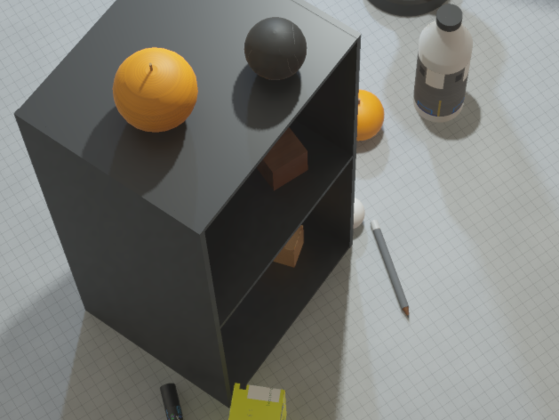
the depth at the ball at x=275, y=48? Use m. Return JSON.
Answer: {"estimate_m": 1.38}
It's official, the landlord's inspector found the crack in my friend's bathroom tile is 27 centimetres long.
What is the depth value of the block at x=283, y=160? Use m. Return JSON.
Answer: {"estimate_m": 1.61}
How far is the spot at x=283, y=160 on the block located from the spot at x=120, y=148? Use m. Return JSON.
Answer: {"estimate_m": 0.25}
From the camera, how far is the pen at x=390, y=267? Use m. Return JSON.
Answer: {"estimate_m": 1.85}
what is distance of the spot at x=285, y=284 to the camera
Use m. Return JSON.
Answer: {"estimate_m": 1.85}
